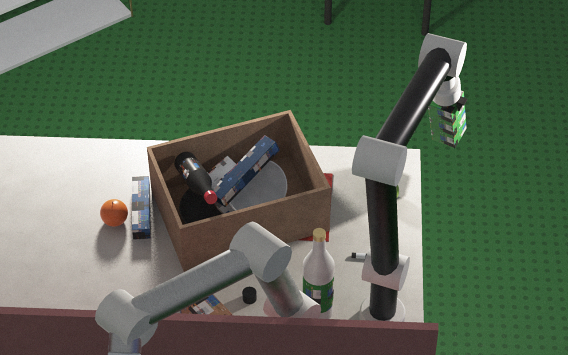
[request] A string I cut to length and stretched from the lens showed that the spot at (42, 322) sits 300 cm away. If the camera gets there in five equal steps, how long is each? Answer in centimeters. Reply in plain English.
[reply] It works out to 60 cm.
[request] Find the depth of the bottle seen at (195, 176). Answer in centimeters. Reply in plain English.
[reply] The bottle seen at (195, 176) sits 338 cm from the camera.
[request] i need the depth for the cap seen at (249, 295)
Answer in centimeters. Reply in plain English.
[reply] The camera is separated from the cap seen at (249, 295) by 332 cm.
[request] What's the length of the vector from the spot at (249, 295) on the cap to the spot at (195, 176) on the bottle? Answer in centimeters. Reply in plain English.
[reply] Measured point to point, the spot at (249, 295) on the cap and the spot at (195, 176) on the bottle are 32 cm apart.
